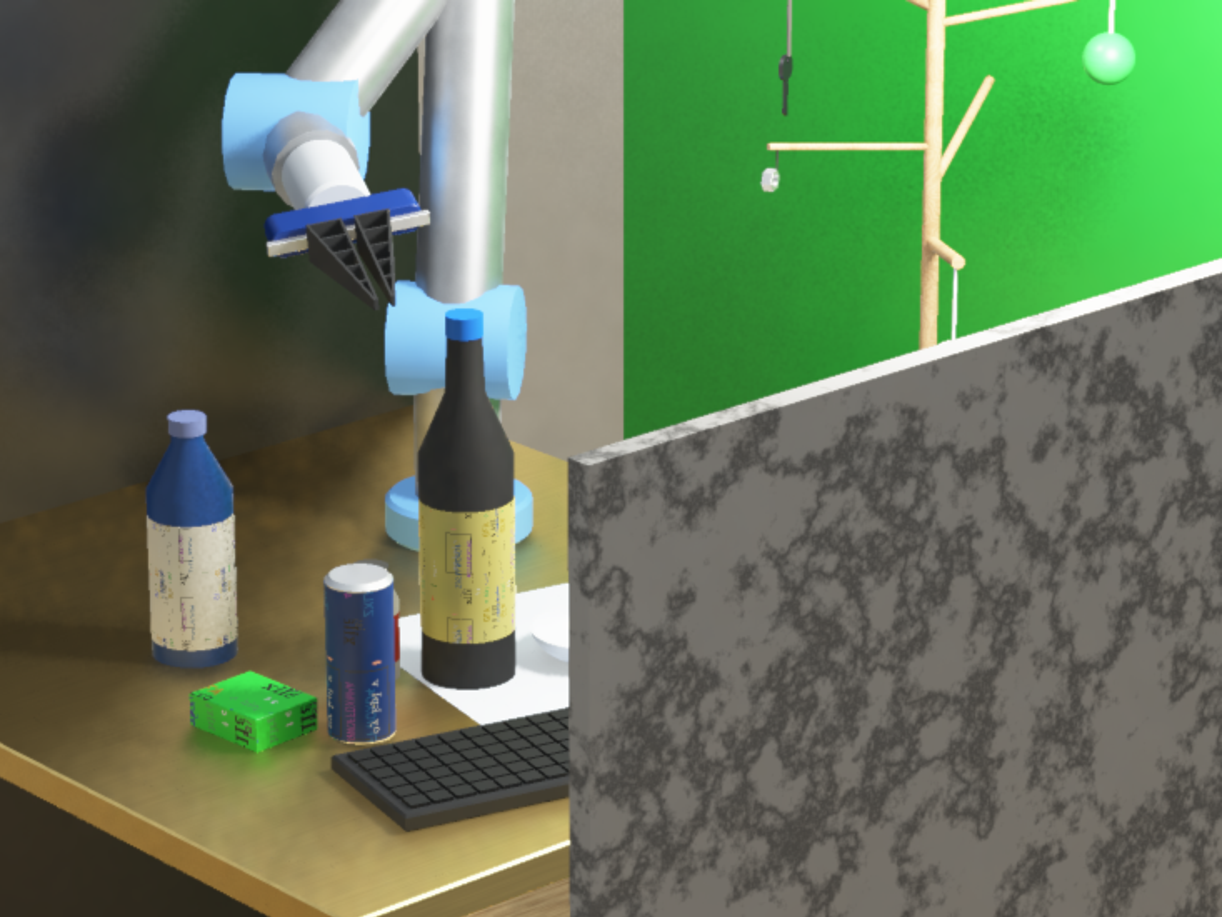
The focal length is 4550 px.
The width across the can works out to 0.05 metres.
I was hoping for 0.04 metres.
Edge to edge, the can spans 0.05 metres.
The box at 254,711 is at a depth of 3.5 metres.
